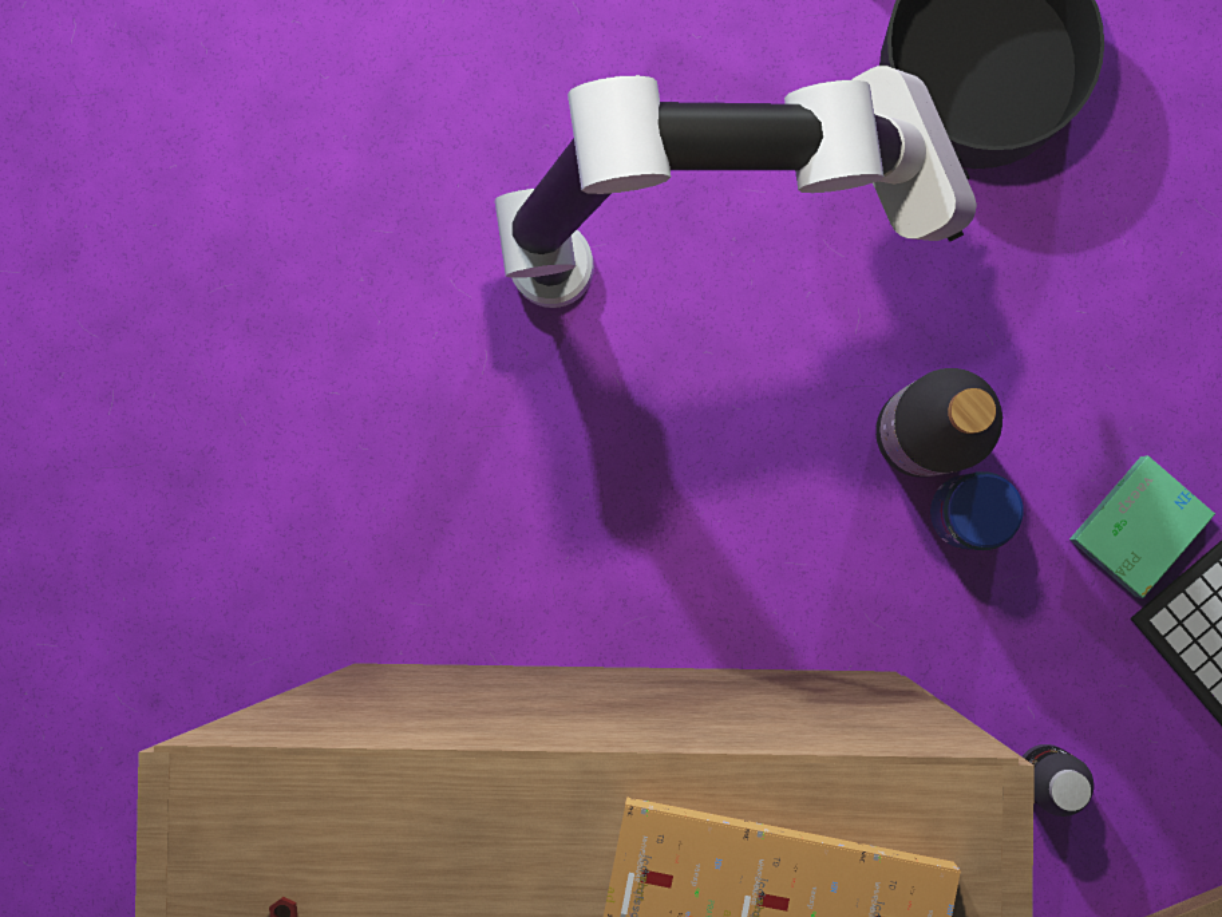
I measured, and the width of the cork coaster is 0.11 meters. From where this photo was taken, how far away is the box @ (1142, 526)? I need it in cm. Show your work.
Actual size ≈ 9.3 cm
Edge pixels: (1104, 570), (1179, 484)
Size in the image = √((1179 − 1104)² + (570 − 484)²) = 114 px
Focal length ≈ 1980 px
Depth = focal length × actual size ÷ size in the image = 1980 × 9.3 ÷ 114 = 161.5 cm
